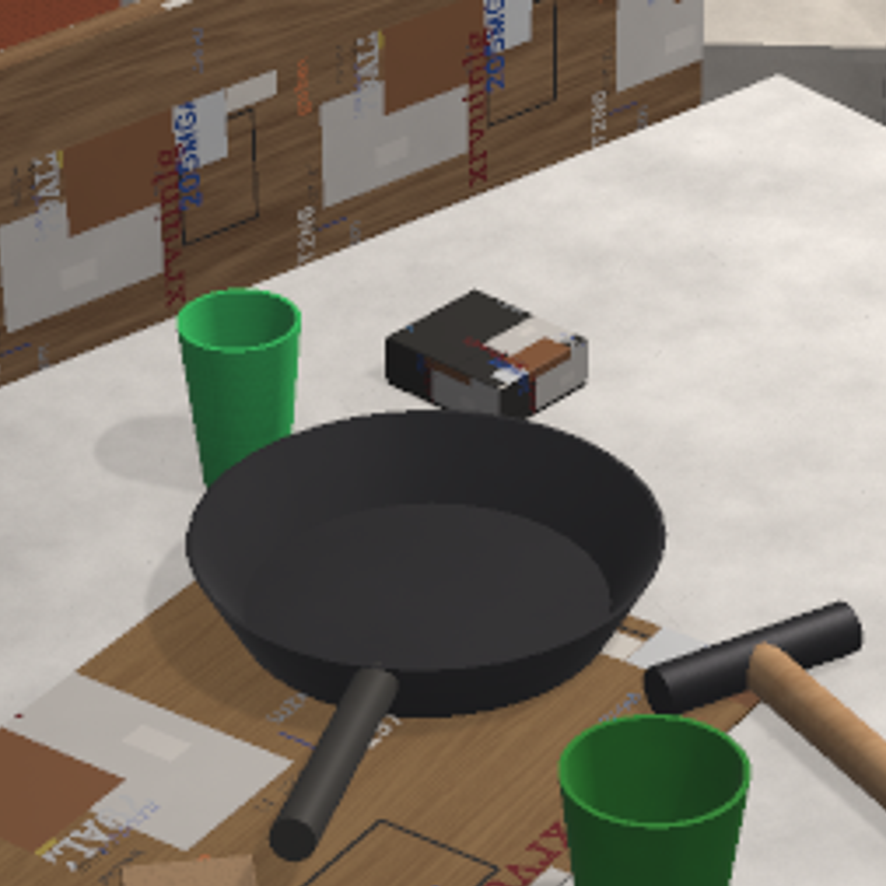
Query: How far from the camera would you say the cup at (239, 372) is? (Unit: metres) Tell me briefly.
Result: Estimated at 2.05 m.
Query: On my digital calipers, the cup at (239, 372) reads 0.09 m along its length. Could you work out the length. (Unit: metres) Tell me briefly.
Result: The answer is 0.09 m.
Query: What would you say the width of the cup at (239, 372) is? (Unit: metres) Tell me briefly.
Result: 0.06 m wide.
